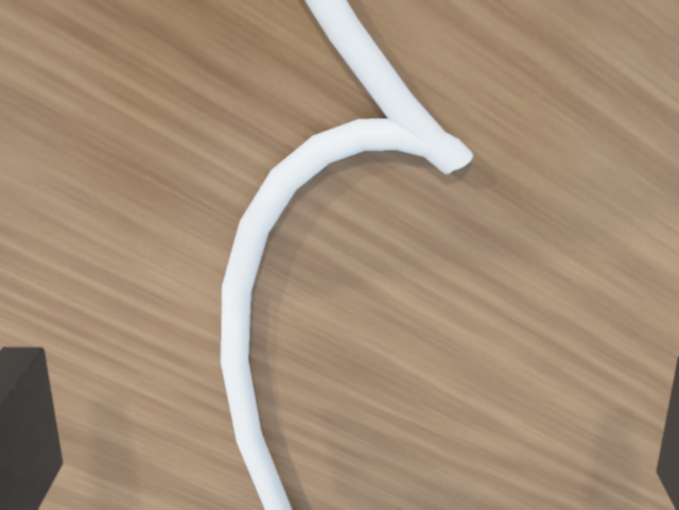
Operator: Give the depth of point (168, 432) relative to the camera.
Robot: approximately 19.3 centimetres
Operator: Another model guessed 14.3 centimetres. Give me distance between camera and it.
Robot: approximately 19.3 centimetres
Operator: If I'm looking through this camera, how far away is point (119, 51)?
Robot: approximately 14.6 centimetres
